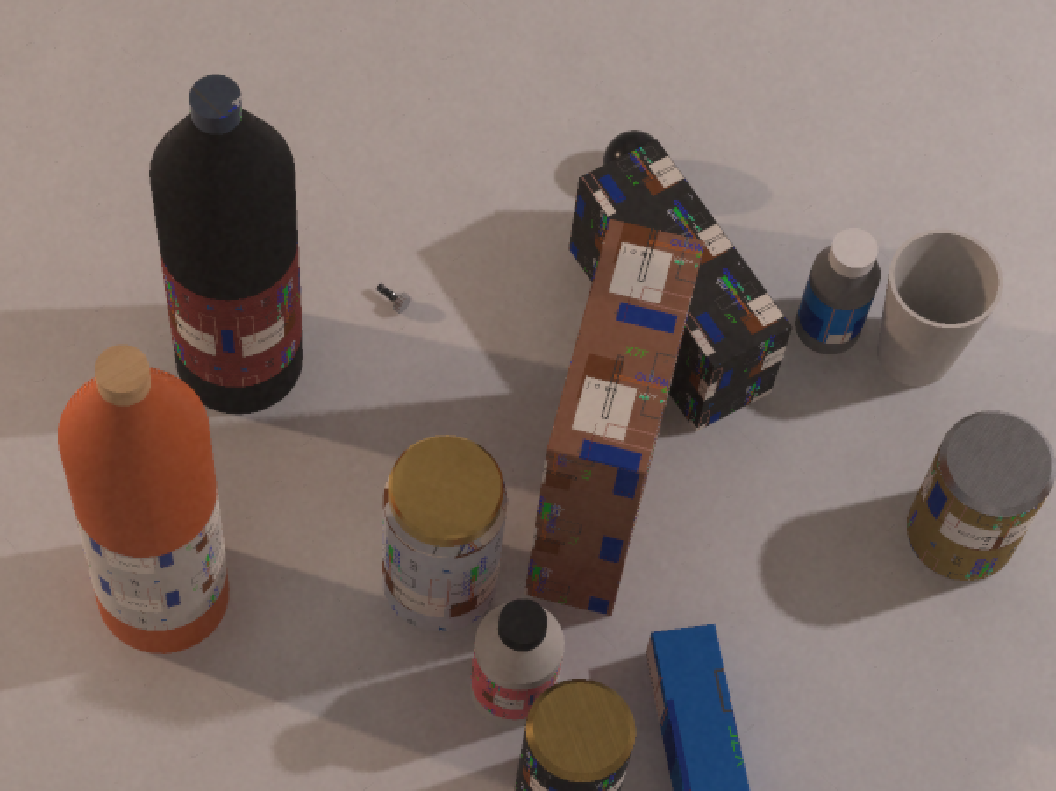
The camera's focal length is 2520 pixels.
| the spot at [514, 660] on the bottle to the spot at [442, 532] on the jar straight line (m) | 0.09 |
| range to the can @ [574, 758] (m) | 1.5 |
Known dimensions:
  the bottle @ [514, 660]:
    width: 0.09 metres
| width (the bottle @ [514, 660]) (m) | 0.09 |
